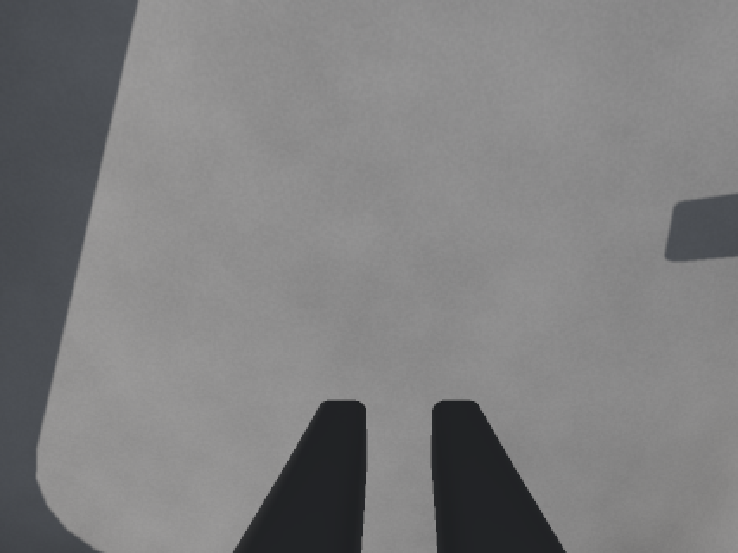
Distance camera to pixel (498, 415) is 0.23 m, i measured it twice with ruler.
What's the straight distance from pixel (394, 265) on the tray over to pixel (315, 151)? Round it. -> It comes to 0.04 m.
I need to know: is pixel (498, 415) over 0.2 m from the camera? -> yes
